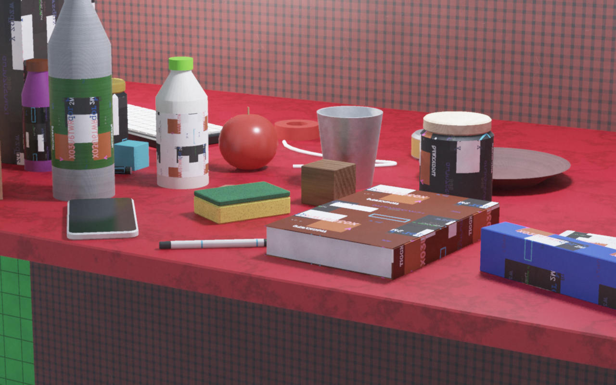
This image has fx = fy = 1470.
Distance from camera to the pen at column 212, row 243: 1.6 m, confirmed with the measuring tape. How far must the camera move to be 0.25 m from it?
That would be 1.35 m.

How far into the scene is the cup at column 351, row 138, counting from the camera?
Depth: 1.85 m.

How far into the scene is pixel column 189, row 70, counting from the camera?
The camera is 1.87 m from pixel column 189, row 70.

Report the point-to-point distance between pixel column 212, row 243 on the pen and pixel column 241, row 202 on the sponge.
I get 0.12 m.

